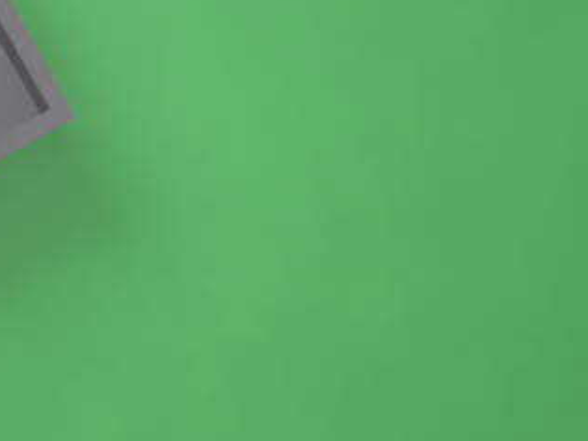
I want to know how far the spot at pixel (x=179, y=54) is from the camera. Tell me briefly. 38.2 centimetres, roughly.
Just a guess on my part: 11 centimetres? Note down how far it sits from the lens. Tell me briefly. The spot at pixel (x=179, y=54) sits about 38.2 centimetres away.
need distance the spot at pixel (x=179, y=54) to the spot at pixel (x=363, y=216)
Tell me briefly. Around 12 centimetres.
